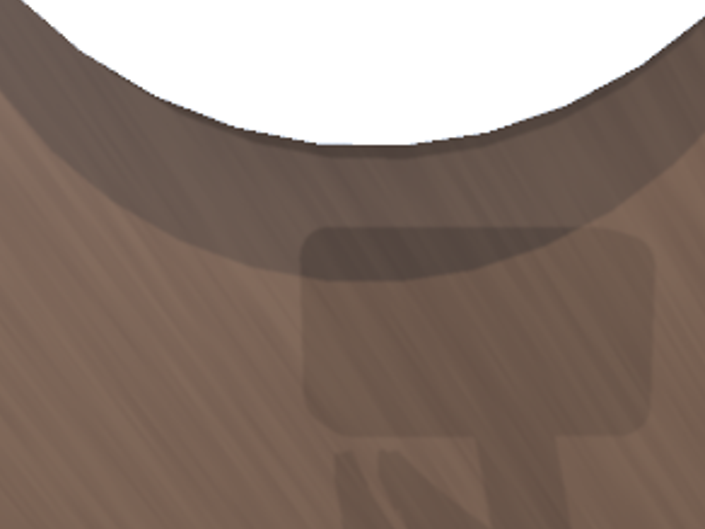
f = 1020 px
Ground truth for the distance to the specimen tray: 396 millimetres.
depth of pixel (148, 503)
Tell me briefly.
About 269 millimetres from the camera.
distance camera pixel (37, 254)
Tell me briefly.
248 millimetres, roughly.
